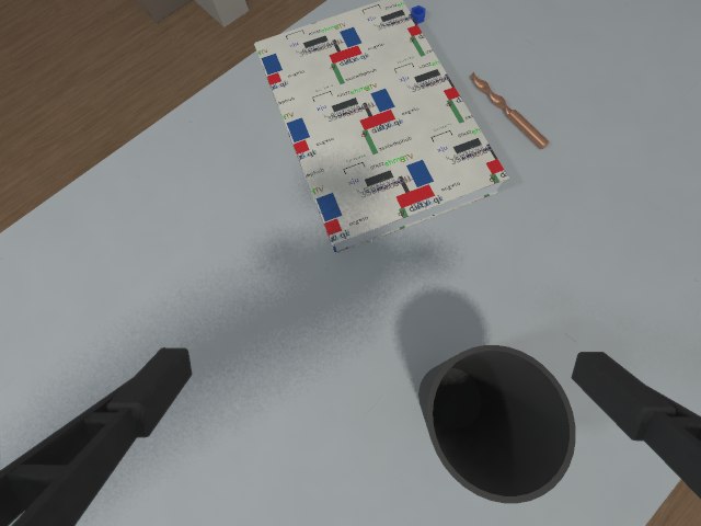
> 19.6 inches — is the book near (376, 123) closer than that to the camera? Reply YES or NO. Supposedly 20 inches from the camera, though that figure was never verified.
YES
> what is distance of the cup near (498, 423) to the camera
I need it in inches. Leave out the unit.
9
